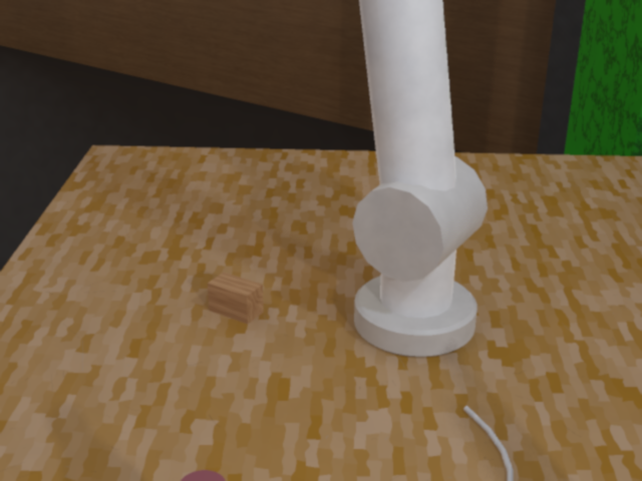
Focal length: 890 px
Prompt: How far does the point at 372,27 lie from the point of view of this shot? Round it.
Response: approximately 88 cm

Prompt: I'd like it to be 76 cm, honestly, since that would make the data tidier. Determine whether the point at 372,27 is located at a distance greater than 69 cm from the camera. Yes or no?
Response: yes

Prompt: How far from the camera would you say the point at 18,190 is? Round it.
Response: approximately 312 cm

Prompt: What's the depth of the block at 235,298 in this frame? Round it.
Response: approximately 103 cm

